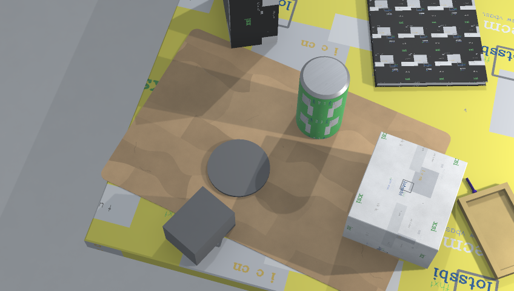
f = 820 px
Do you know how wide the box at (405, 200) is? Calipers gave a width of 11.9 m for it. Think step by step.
11.9 m can't be right, so I'll go by the picture.
Distance ≈ 104.4 cm
Endpoints: (360, 184), (449, 216)
Size in pixels = sqrt((449 - 360)^2 + (216 - 184)^2) = 95 px
True size = distance * size in pixels / focal length = 104.4 * 95 / 820 = 12.1 cm
